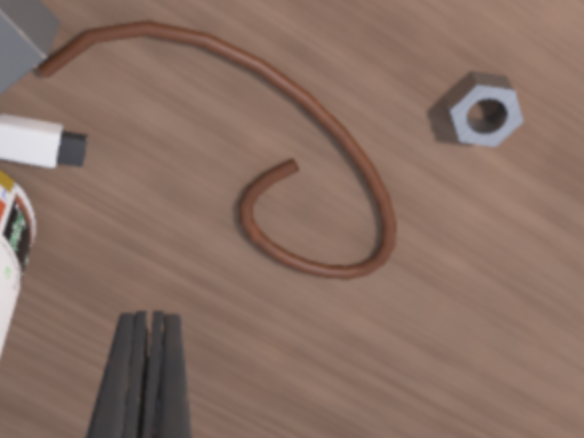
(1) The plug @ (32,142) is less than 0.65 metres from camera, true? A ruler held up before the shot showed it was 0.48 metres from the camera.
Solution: Yes
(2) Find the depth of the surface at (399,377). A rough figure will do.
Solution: Roughly 0.59 metres
